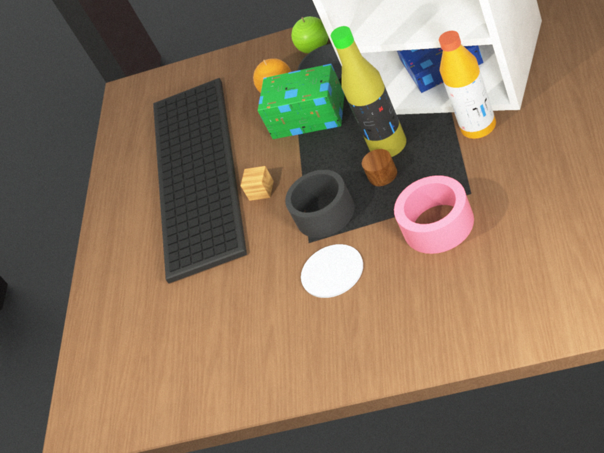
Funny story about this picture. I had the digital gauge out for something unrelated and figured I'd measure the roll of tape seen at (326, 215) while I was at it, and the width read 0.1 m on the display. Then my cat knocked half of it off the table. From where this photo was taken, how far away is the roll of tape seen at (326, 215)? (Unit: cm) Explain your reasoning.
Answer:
Actual size = 10.0 cm (from the question)
Endpoints: (292, 217), (347, 189)
Size in the image = √((347 − 292)² + (217 − 189)²) = 62 px
Focal length ≈ 1090 px
Distance = focal length × actual size / size in the image = 1090 × 10.0 / 62 = 175.8 cm
